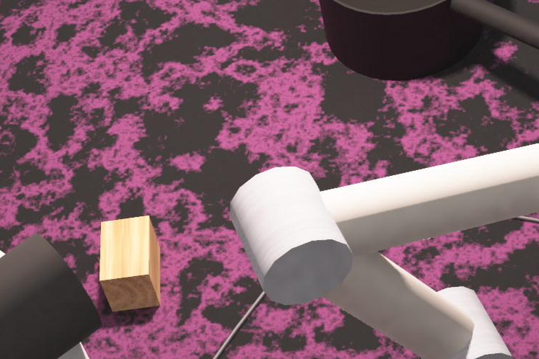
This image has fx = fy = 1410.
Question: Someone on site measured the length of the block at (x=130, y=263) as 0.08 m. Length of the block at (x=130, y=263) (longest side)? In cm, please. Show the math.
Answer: Physical size ≈ 8.0 cm (as stated)
So the length is 8.0 cm.
